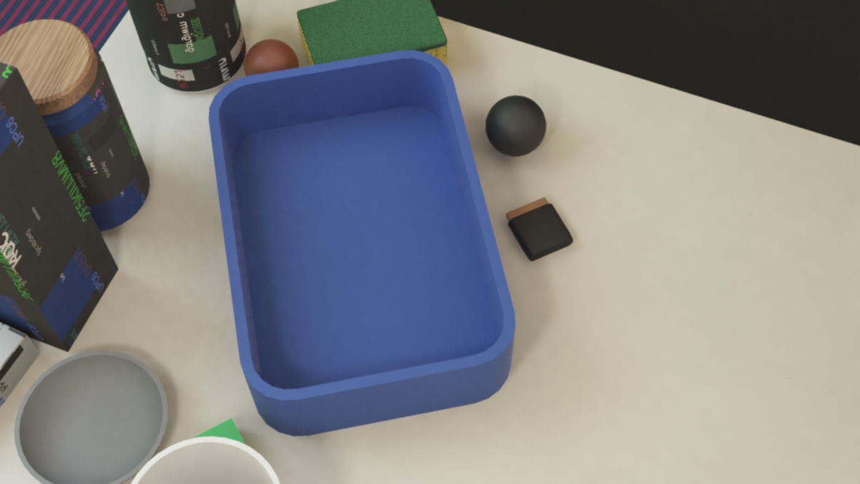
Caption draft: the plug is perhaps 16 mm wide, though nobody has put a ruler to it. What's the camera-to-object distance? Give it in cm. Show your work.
True size ≈ 3.4 cm
Opposite edges: (517, 241), (559, 216)
Size in pixels = √((559 - 517)² + (241 - 216)²) = 49 px
Focal length ≈ 1170 px
Distance from the camera = focal length · true size / size in pixels = 1170 · 3.4 / 49 = 81.2 cm
